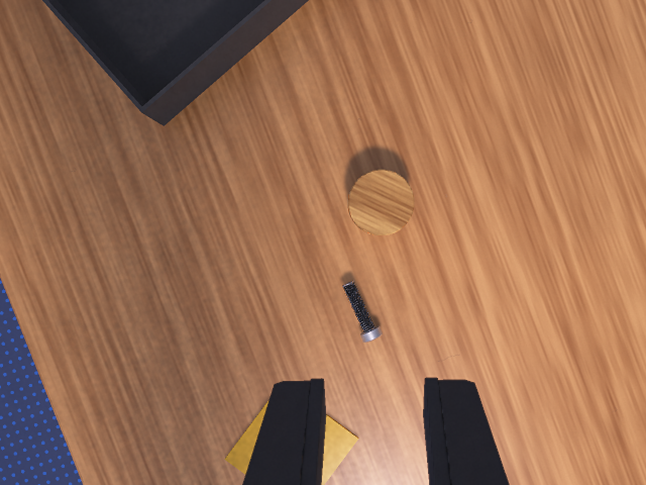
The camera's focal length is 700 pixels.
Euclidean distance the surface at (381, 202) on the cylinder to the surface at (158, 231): 13 centimeters.
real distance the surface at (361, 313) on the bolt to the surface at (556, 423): 13.4 centimeters.
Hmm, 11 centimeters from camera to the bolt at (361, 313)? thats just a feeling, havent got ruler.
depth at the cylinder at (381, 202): 38.3 centimeters.
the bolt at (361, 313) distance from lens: 39.9 centimeters.
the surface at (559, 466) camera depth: 40.7 centimeters.
